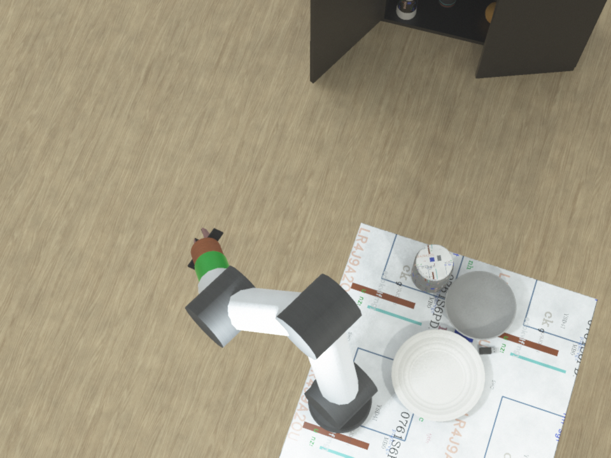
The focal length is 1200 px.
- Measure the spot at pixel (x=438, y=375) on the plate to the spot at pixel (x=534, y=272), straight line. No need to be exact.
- Around 0.9 metres, point to point.
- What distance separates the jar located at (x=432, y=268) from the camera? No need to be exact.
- About 2.6 metres from the camera.
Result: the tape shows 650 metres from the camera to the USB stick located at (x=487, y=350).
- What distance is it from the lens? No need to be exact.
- It looks closer to 2.6 metres, so I'd double-check that 650 metres.
